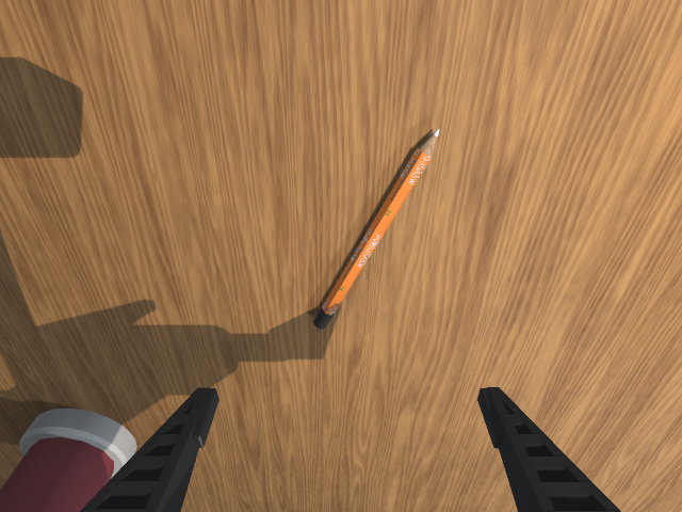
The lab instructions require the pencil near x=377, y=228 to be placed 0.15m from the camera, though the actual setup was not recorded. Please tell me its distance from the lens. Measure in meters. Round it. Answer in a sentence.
In camera coordinates, the pencil near x=377, y=228 has a depth of 0.21m.
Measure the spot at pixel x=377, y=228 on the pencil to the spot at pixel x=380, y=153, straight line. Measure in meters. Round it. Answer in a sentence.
The spot at pixel x=377, y=228 on the pencil and the spot at pixel x=380, y=153 are 0.04m apart.
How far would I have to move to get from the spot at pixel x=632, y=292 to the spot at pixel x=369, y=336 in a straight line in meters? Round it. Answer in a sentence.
Taking depth into account, the spot at pixel x=632, y=292 and the spot at pixel x=369, y=336 are 0.18m apart.
